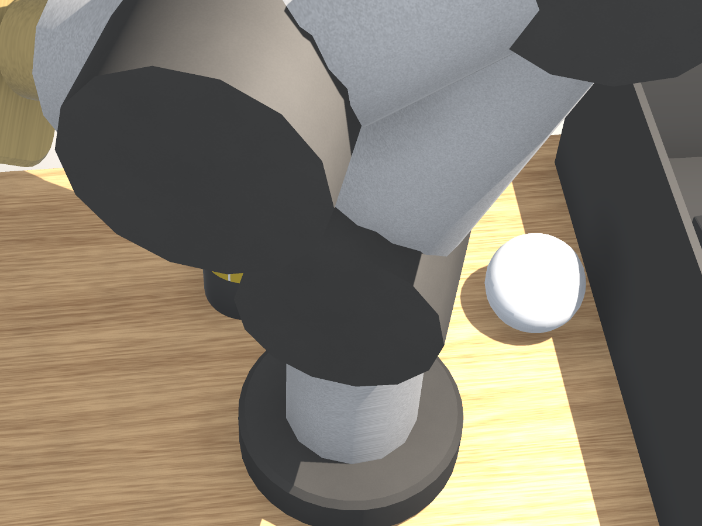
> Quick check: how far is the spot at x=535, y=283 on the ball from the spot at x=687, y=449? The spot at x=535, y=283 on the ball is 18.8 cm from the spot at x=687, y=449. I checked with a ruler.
18.8 cm
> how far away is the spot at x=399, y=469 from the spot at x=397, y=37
approx. 45.2 cm
